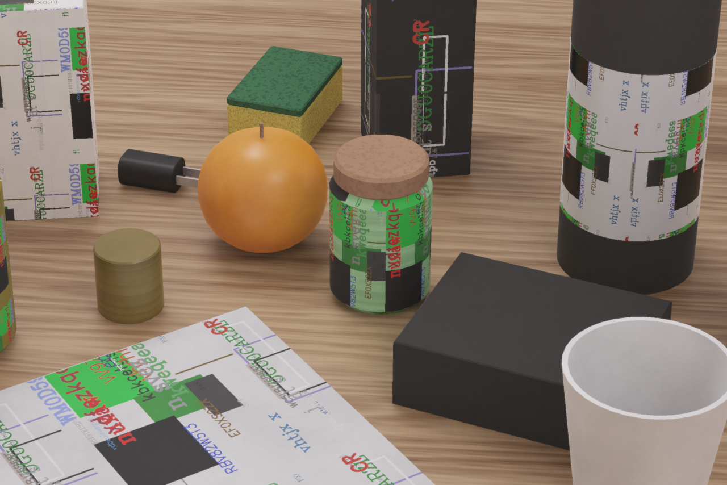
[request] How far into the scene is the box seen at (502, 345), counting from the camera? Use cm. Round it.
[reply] Somewhere near 117 cm.
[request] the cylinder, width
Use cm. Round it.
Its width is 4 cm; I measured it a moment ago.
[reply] The answer is 4 cm.
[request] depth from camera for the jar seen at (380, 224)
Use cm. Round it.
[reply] 122 cm.
